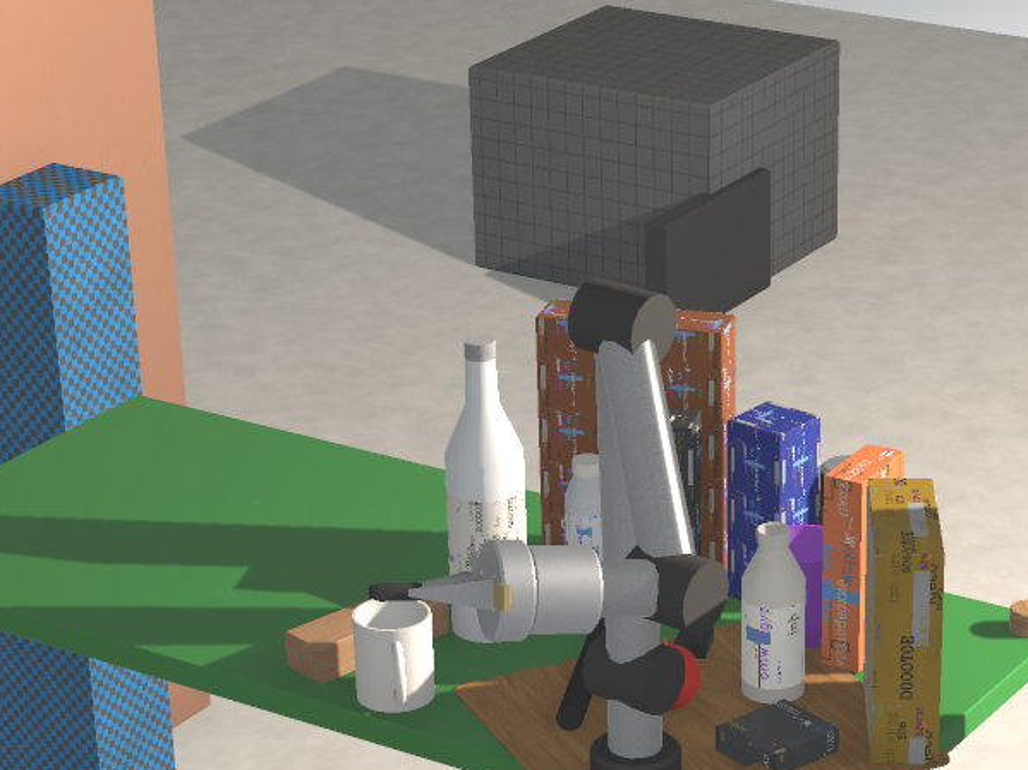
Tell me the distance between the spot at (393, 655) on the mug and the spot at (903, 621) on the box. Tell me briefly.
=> 1.6 feet
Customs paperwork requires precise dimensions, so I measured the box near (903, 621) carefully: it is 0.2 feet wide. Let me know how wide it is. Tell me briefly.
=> 0.2 feet
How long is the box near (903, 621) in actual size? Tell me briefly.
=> 0.8 feet.
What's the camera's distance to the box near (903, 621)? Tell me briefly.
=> Depth: 8.7 feet.
